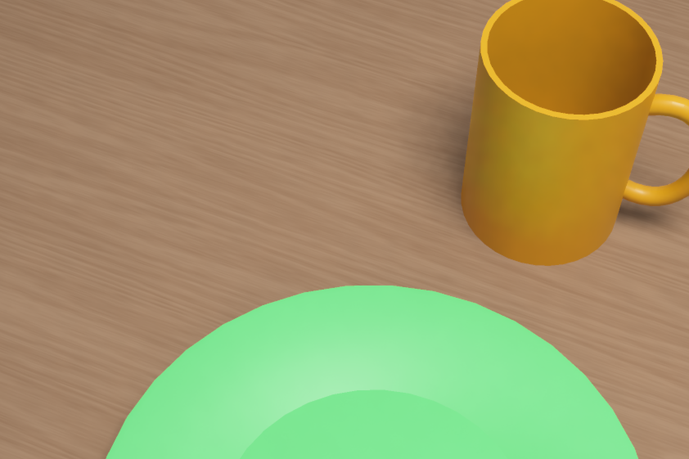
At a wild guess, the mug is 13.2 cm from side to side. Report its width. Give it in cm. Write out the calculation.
Depth ≈ 56.7 cm
Endpoints: (463, 178), (662, 61)
Size in pixels = √((662 - 463)² + (178 - 61)²) = 231 px
Focal length ≈ 1190 px
True size = depth · size in pixels / focal length = 56.7 · 231 / 1190 = 11.0 cm
